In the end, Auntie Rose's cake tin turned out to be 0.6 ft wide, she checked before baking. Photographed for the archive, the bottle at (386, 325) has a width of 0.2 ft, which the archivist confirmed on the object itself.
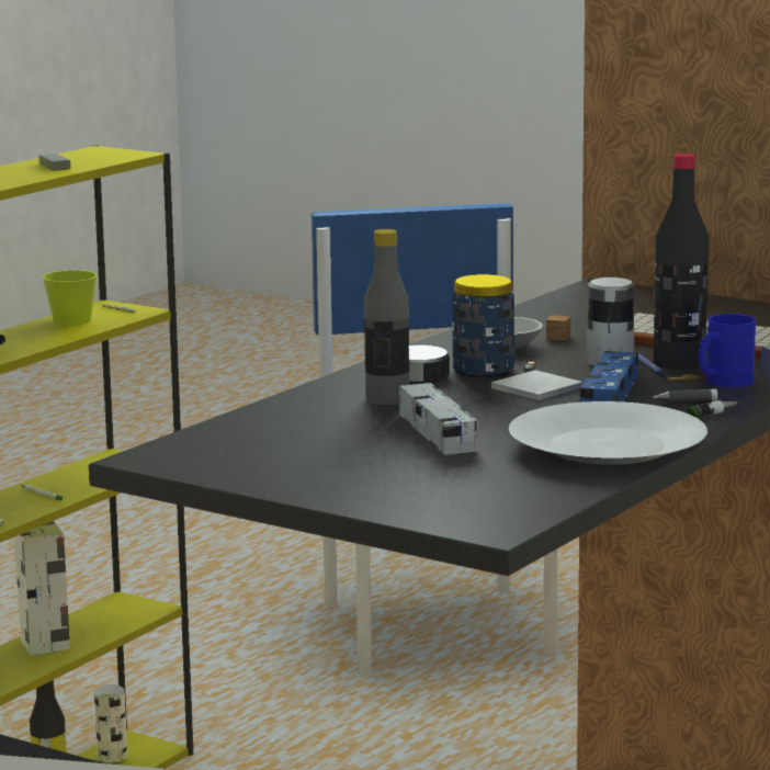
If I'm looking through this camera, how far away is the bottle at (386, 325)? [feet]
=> The depth is 10.3 ft.
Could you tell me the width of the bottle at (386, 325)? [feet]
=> No need to estimate: it's 0.2 ft.
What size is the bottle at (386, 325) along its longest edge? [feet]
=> 0.8 ft end to end.
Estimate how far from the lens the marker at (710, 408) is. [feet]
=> The depth is 10.2 ft.
